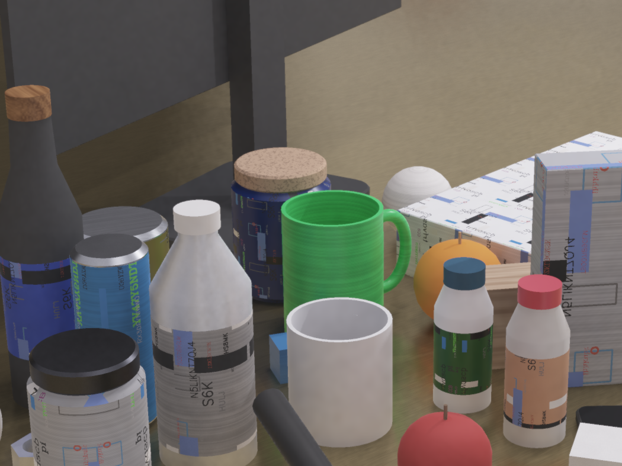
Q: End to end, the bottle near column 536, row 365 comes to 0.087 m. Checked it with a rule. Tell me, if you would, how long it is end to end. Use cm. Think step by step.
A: True size = 8.7 cm, as given
So the length is 8.7 cm.
